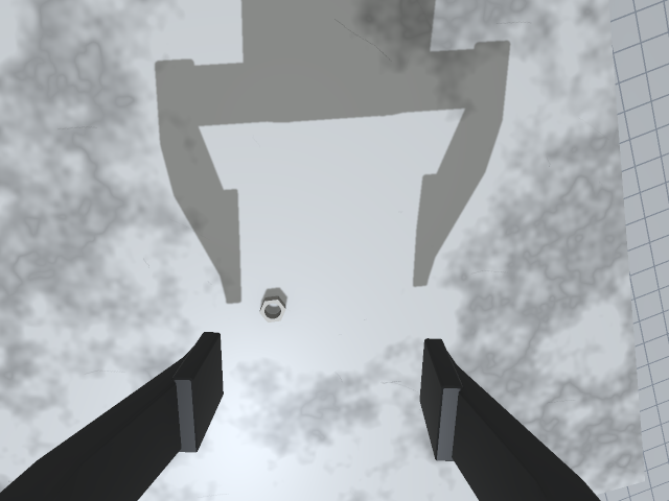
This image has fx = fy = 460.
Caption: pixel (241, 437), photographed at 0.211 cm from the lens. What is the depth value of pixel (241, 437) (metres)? About 0.211 m, going by the photo. Is 0.211 cm a typo?
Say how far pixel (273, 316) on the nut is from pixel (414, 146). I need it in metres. About 0.092 m.
